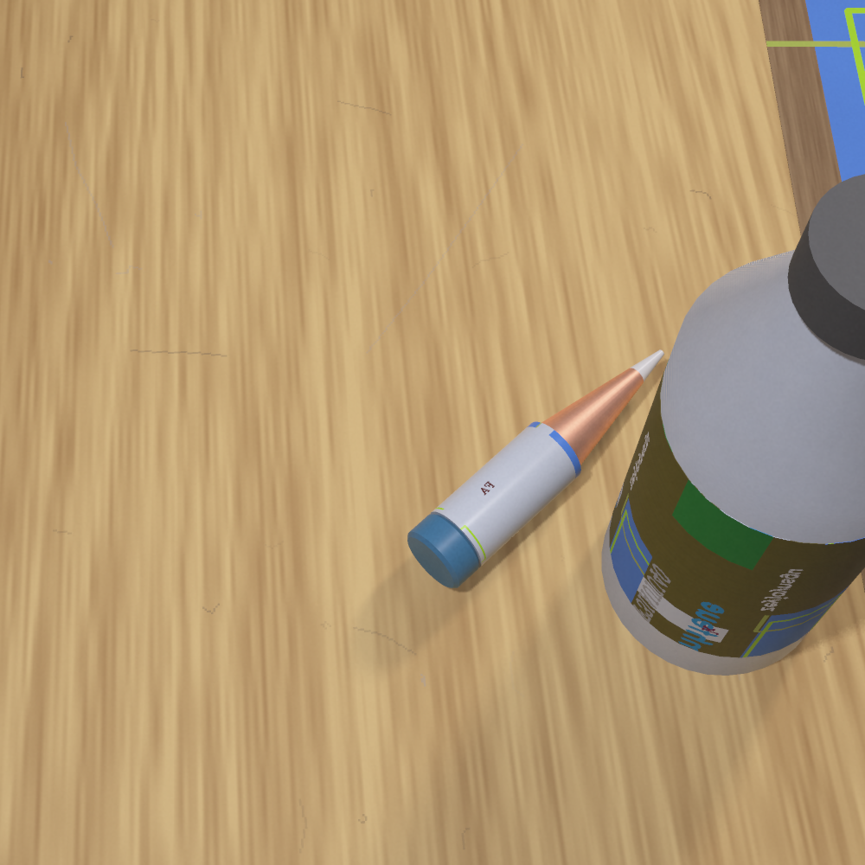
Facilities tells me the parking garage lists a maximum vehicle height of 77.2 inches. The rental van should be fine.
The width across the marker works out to 0.7 inches.
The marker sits 13.4 inches from the camera.
